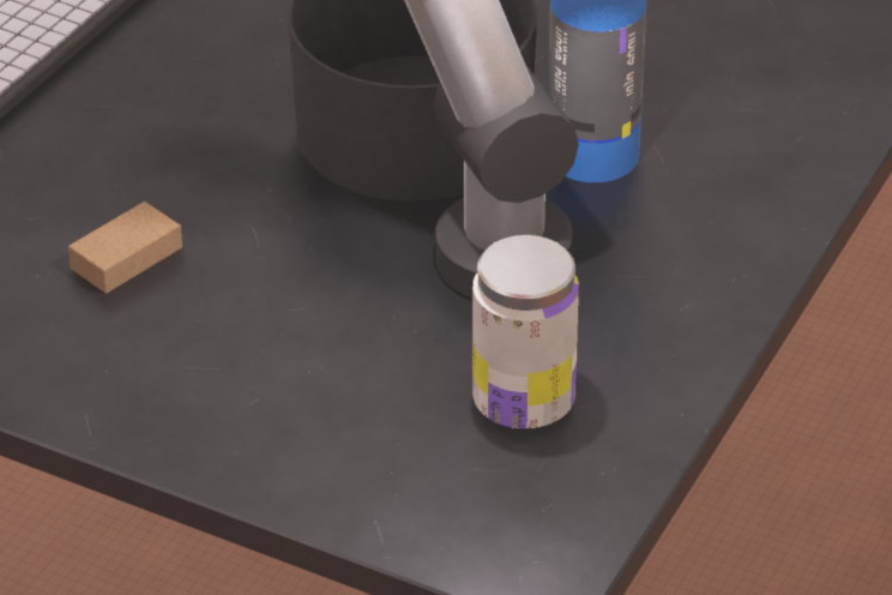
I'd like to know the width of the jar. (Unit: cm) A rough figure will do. 7
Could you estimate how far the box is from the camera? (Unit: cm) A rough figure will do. 226
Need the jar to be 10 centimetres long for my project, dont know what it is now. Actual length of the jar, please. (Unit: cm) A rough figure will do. 14
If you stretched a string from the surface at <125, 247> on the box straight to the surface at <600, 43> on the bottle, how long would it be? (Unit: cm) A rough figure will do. 40
